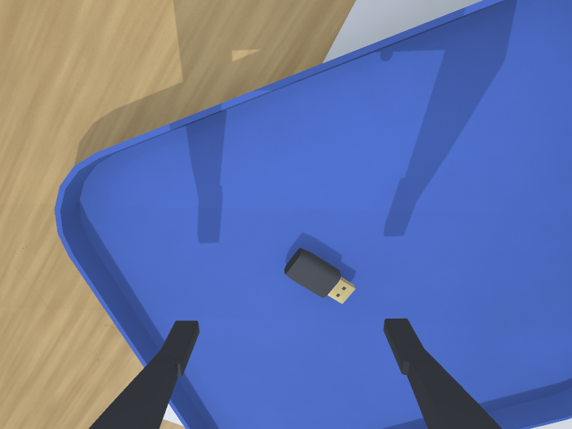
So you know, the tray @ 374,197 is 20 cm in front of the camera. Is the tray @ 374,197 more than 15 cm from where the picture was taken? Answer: yes
